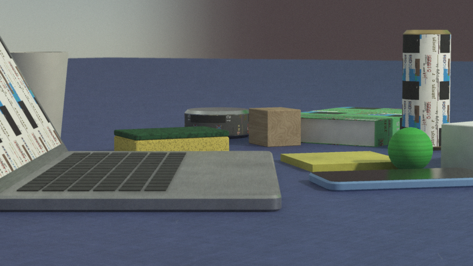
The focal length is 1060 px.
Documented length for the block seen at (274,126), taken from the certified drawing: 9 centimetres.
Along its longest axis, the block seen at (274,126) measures 9 centimetres.
